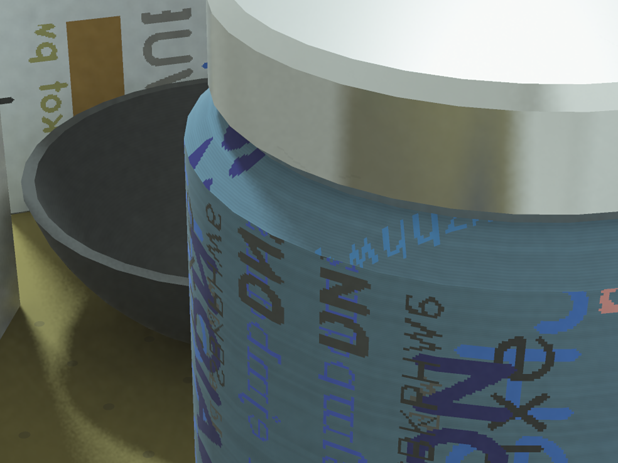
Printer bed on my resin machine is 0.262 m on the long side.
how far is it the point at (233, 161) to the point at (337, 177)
0.018 m.

